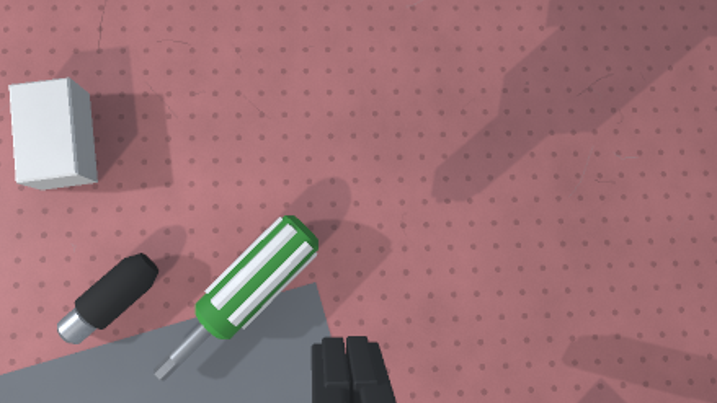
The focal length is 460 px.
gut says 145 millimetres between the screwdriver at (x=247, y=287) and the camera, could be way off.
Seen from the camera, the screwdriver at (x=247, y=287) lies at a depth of 197 millimetres.
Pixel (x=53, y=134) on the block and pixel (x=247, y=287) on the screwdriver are 111 millimetres apart.
